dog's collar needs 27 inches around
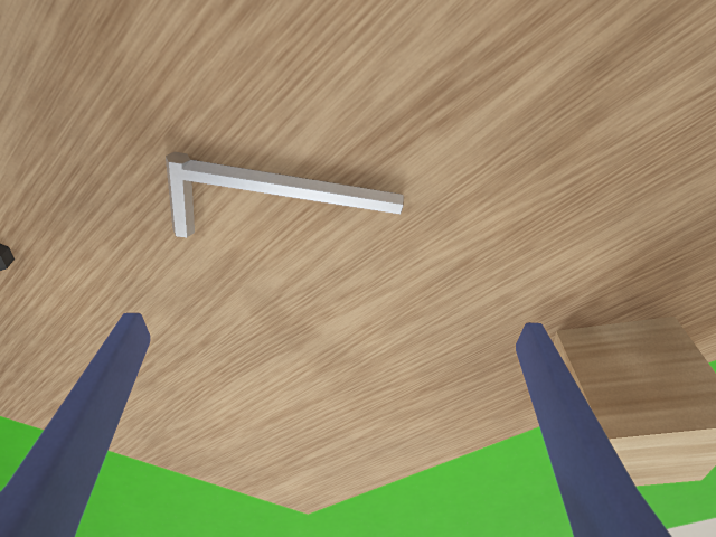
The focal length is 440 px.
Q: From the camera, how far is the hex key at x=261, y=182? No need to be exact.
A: ~5 inches
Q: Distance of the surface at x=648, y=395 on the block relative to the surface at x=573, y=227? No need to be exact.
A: ~3 inches
